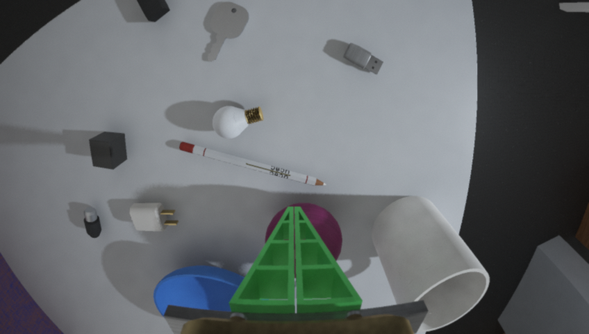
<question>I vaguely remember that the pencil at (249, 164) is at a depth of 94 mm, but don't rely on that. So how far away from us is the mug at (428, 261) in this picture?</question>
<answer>166 mm</answer>
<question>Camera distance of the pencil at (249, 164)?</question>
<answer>219 mm</answer>
